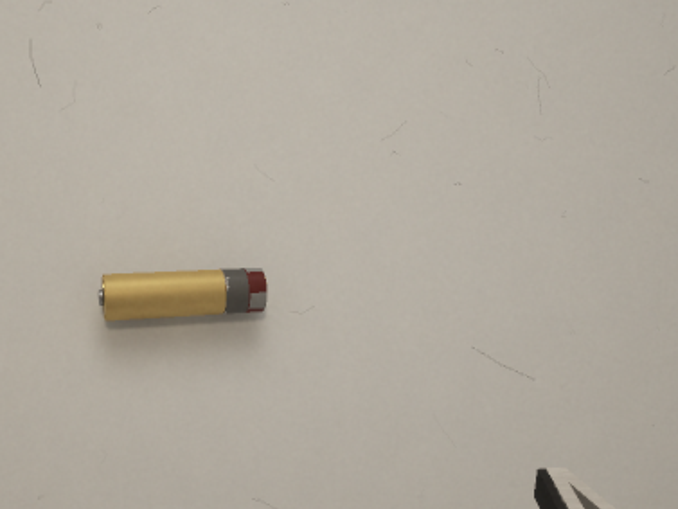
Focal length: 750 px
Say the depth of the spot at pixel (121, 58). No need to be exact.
0.25 m.
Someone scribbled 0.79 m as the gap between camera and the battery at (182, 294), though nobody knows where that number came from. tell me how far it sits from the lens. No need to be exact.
0.22 m.
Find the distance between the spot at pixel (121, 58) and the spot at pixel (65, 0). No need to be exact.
0.03 m.
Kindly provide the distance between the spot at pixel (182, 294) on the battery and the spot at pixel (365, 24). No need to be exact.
0.14 m.
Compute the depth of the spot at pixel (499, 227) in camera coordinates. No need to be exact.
0.29 m.
